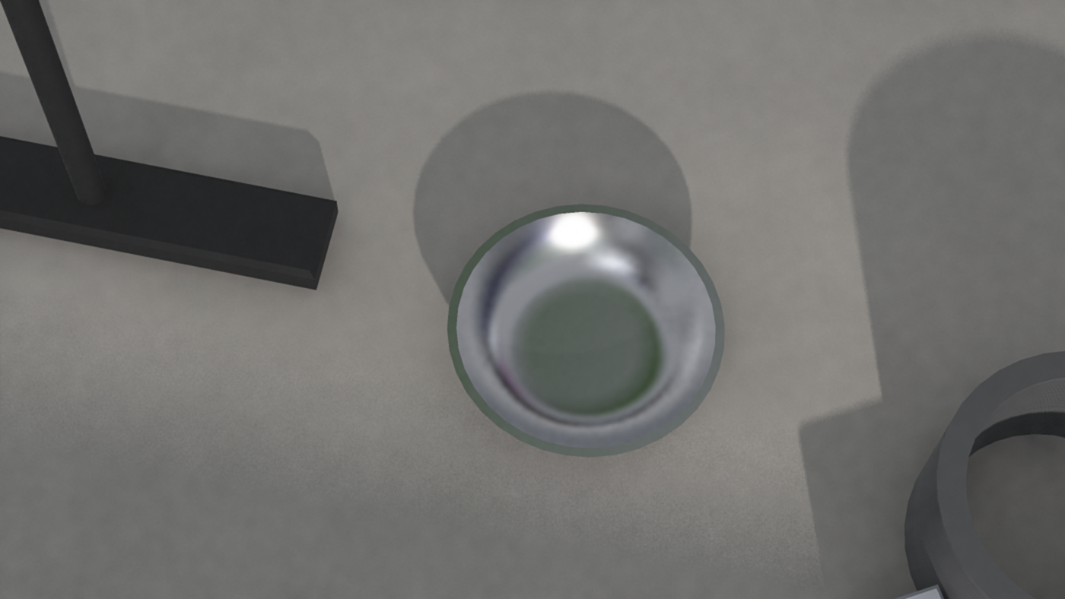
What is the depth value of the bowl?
In camera coordinates, the bowl has a depth of 638 mm.
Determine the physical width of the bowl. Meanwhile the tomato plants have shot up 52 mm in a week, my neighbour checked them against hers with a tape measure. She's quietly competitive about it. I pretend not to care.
The width across the bowl works out to 89 mm.
